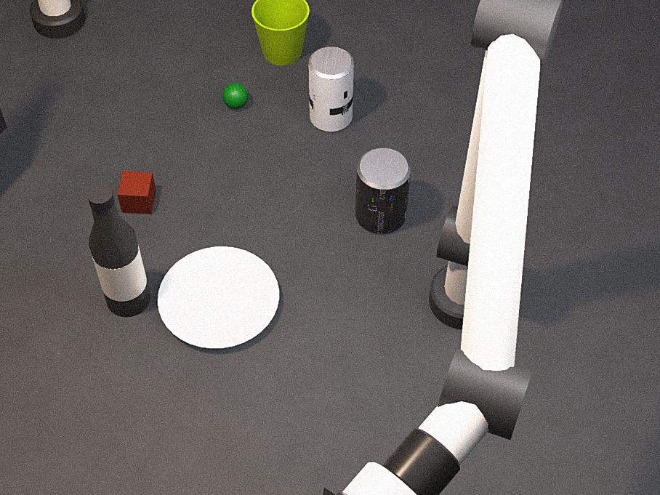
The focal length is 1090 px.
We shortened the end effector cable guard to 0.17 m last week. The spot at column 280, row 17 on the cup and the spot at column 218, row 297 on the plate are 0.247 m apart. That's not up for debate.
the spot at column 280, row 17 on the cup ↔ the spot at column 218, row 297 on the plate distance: 0.247 m
